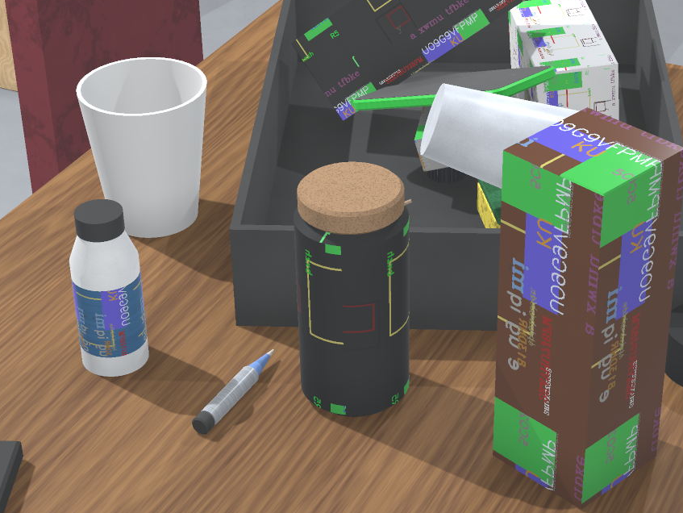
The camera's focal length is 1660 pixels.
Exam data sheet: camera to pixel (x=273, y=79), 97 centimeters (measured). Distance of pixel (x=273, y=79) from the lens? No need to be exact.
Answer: 97 centimeters
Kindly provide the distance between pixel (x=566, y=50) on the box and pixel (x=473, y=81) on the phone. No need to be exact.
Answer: Around 8 centimeters
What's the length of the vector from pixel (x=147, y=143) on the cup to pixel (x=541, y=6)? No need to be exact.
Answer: Around 29 centimeters
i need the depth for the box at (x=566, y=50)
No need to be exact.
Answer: Around 98 centimeters
